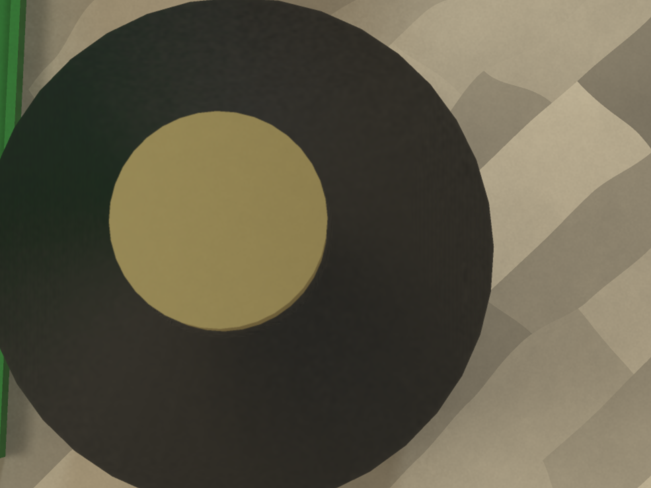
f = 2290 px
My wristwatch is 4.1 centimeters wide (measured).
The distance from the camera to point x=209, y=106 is 34.8 centimeters.
